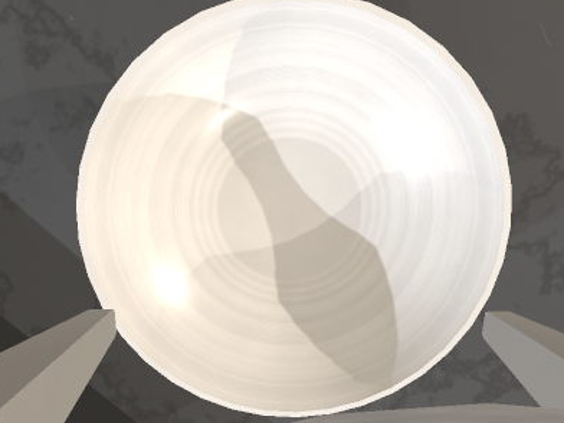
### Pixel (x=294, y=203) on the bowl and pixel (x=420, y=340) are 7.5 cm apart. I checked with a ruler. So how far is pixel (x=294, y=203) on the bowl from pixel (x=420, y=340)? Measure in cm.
7.5

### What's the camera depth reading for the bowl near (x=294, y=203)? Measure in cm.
18.8

